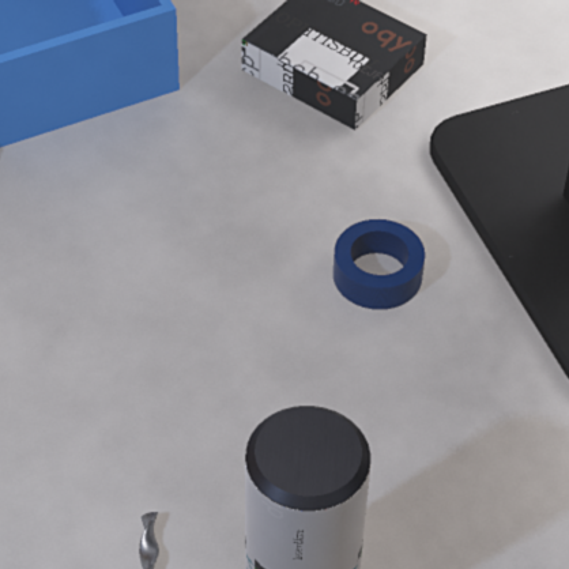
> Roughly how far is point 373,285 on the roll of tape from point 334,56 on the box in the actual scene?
0.174 m
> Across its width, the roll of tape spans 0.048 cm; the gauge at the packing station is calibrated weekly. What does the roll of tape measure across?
0.048 cm can't be right. It looks like about 0.048 m.
